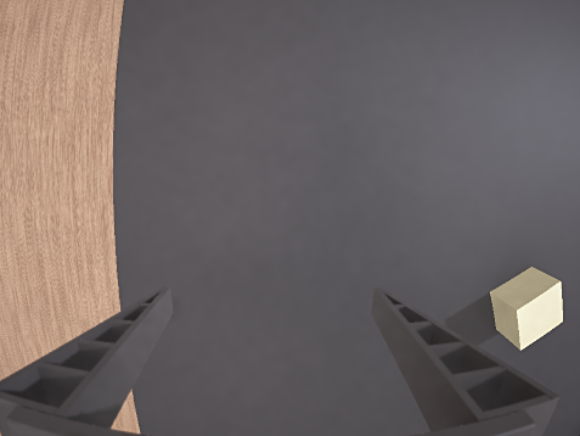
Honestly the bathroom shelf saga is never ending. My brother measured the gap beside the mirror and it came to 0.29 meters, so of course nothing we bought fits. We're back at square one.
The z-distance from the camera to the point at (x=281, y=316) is 0.223 meters.
